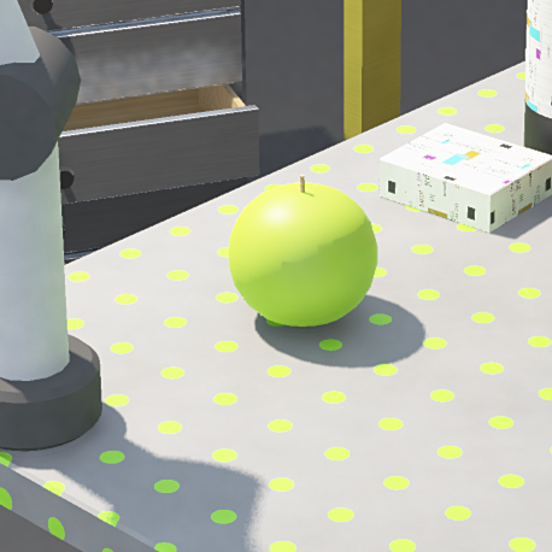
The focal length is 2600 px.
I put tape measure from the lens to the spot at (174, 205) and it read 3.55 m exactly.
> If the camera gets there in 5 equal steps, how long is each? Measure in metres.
0.71m.
